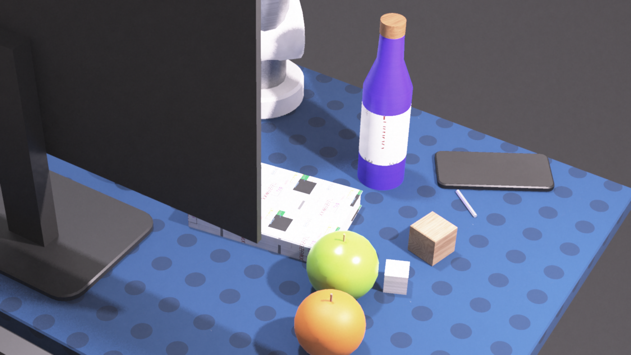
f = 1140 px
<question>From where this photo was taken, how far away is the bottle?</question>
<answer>Approximately 1.36m</answer>
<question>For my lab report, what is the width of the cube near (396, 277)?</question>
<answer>Approximately 0.03m</answer>
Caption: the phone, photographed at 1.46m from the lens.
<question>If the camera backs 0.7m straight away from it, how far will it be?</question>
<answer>2.16m</answer>
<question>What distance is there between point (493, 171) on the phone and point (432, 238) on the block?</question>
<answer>Approximately 0.19m</answer>
